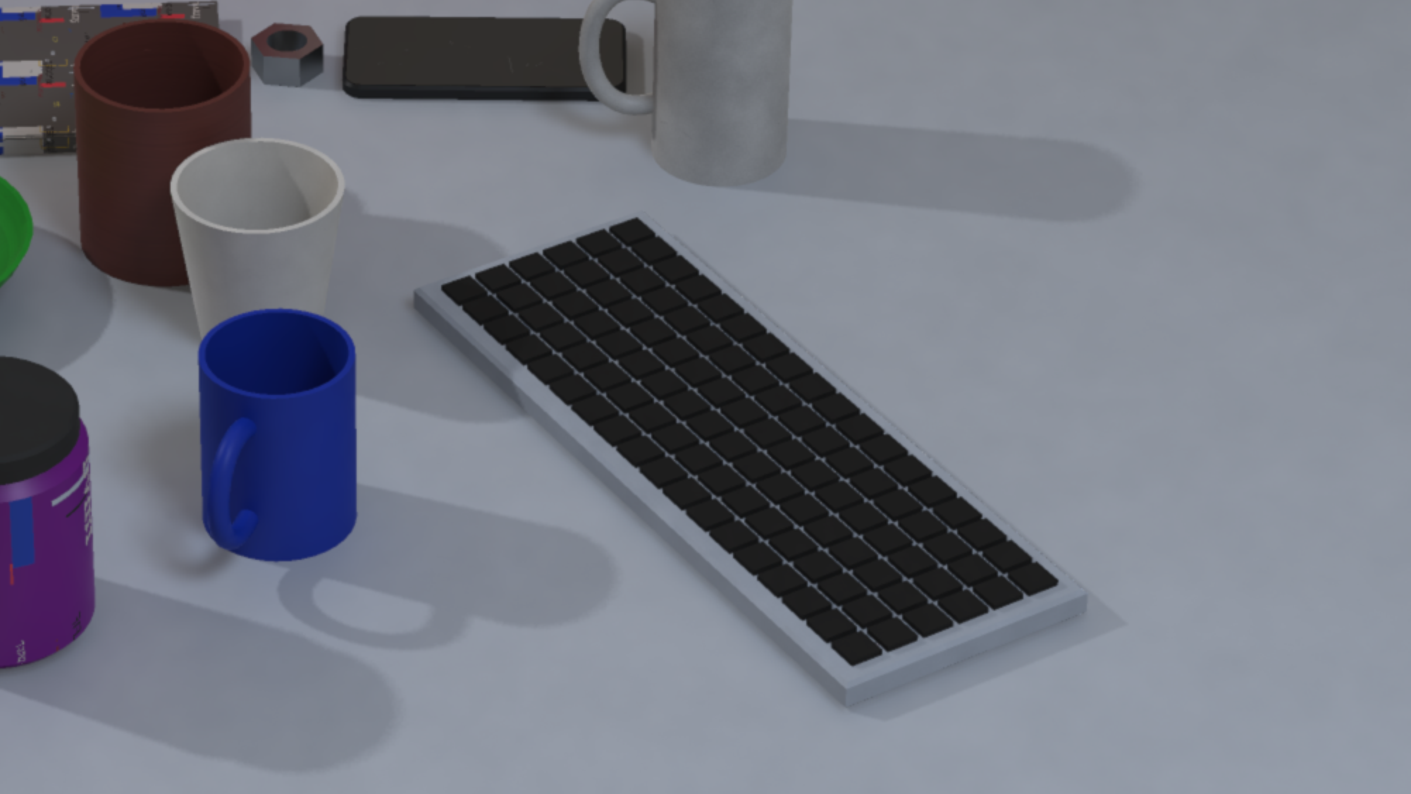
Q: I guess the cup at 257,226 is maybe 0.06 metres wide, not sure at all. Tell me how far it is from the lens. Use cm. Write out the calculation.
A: Real size ≈ 7.5 cm
Endpoints: (181, 246), (339, 215)
Size in pixels = √((339 − 181)² + (246 − 215)²) = 161 px
Focal length ≈ 5850 px
Depth = focal length × real size / size in pixels = 5850 × 7.5 / 161 = 272.5 cm
